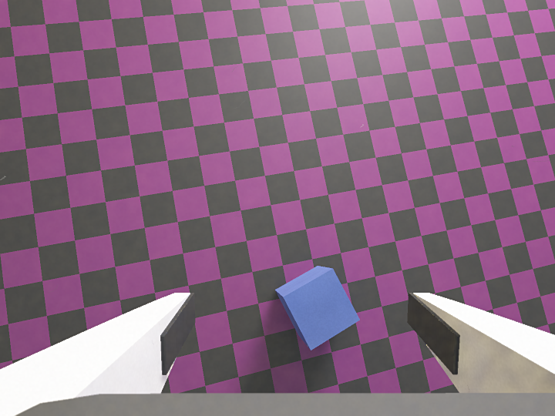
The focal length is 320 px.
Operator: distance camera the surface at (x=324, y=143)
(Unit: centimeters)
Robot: 19 cm
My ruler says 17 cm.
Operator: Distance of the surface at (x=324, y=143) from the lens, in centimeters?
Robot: 17 cm
